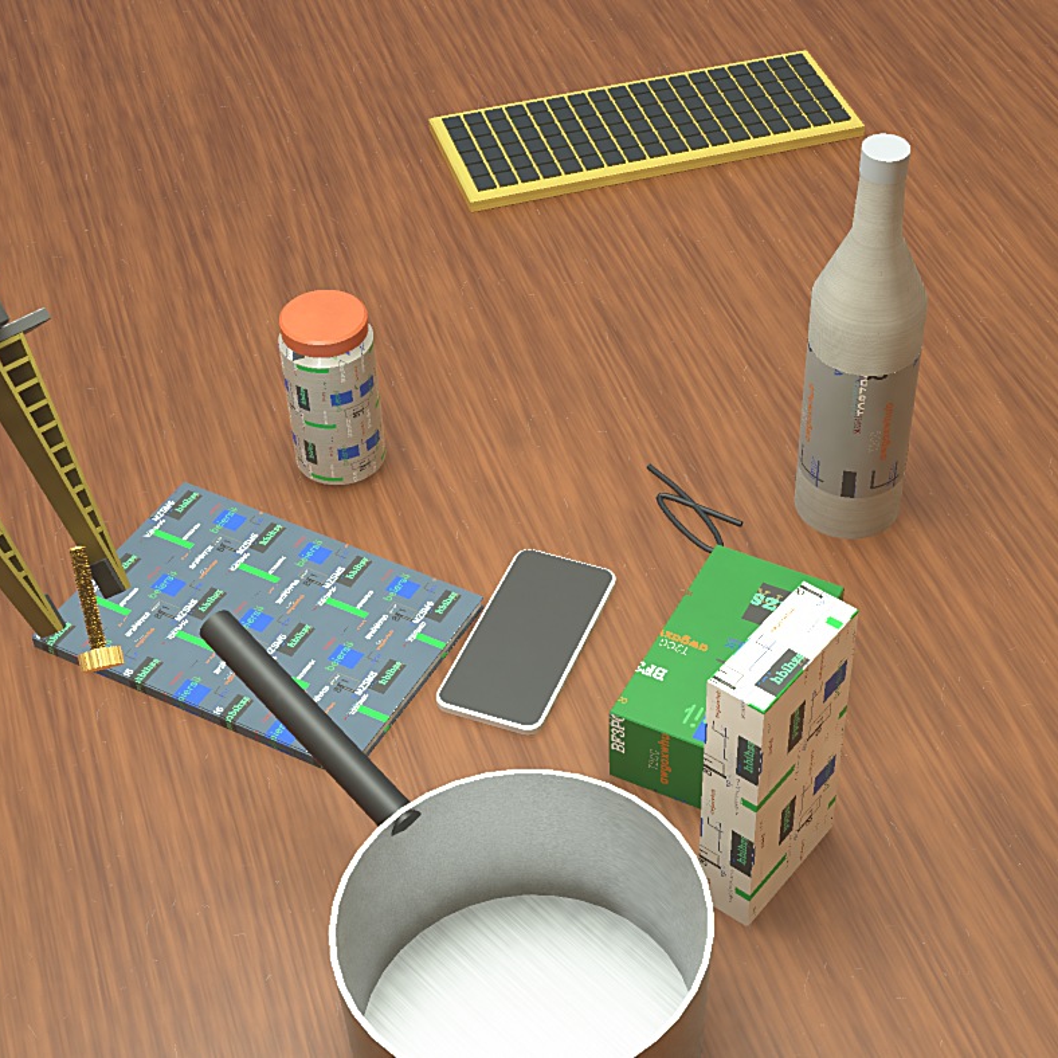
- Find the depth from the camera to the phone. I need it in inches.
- roughly 53 inches
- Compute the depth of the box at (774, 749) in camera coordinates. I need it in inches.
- roughly 43.4 inches
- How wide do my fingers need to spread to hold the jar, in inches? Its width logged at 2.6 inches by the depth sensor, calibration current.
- 2.6 inches
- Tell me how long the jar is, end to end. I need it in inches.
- roughly 5.9 inches
